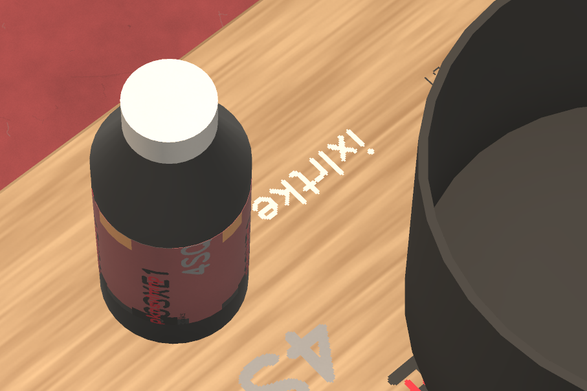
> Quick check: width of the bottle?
5.1 cm.
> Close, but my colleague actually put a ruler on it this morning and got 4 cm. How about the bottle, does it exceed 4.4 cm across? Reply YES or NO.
NO.
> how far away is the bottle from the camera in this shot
57.7 cm.
